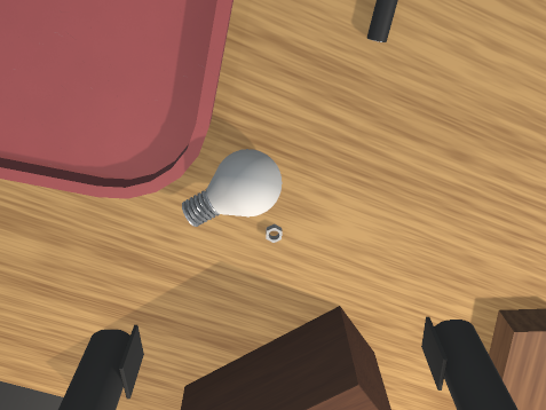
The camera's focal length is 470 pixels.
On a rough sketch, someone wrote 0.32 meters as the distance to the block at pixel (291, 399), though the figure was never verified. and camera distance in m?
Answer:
It's roughly 0.285 meters from the lens.
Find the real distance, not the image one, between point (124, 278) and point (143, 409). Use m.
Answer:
Looks like 0.119 meters.
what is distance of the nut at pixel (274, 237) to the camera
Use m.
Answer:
Looks like 0.297 meters.
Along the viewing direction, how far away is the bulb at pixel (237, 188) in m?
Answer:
Somewhere near 0.244 meters.
